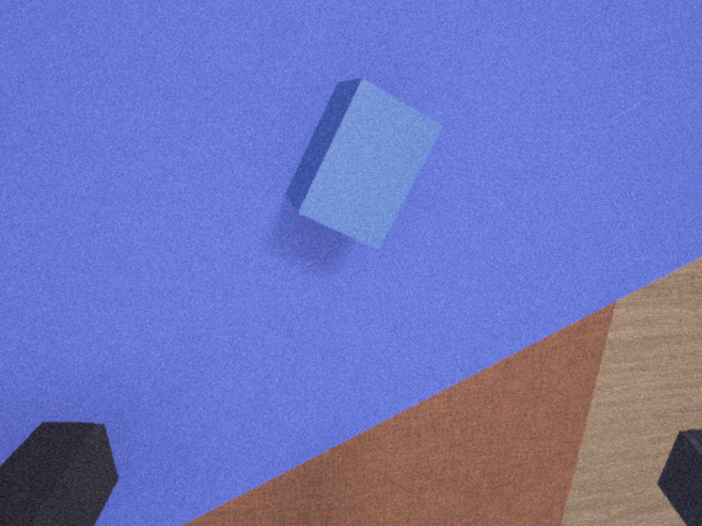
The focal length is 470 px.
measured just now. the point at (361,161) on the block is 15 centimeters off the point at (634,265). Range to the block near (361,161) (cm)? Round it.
~14 centimeters.

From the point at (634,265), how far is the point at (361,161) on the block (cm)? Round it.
15 centimeters.

